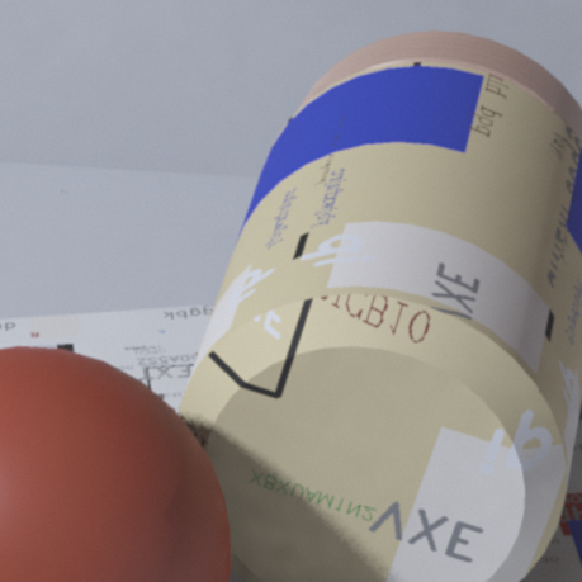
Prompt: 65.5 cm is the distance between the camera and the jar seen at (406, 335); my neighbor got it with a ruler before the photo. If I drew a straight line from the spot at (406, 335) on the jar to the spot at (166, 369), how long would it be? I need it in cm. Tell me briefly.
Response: 13.1 cm

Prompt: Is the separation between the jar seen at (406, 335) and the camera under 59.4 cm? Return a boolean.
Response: false

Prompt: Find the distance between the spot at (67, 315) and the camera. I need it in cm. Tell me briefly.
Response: 79.7 cm from the camera.

